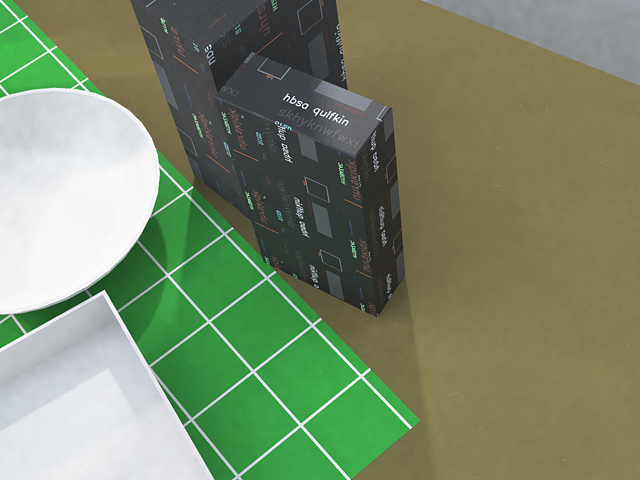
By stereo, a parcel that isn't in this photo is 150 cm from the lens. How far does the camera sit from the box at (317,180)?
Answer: 53.4 cm from the camera.
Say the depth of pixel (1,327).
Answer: It's 66 cm away.
